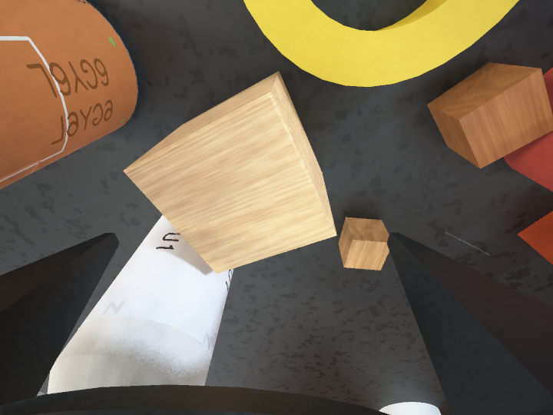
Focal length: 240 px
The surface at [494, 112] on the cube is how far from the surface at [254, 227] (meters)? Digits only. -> 0.112
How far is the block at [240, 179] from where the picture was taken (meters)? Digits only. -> 0.09
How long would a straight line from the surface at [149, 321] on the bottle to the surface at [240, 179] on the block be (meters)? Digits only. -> 0.069
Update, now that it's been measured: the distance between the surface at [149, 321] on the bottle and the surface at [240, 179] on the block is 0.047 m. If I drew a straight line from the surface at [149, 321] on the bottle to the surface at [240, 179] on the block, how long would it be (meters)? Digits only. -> 0.047
